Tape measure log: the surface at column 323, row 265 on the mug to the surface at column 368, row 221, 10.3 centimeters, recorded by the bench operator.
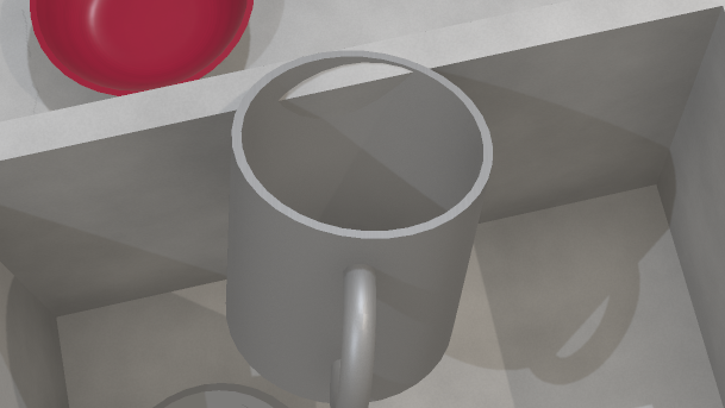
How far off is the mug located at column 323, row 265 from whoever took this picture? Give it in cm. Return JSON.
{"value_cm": 42.6}
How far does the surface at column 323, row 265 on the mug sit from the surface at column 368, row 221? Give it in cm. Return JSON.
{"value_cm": 10.3}
